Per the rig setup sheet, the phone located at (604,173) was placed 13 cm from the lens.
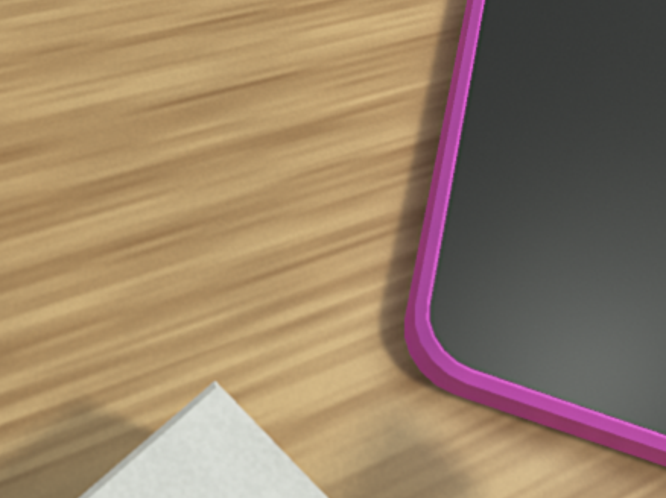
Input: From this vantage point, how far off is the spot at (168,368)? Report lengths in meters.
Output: 0.103
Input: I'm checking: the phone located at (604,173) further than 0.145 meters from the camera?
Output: nope
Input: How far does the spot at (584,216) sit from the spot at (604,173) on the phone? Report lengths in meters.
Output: 0.009
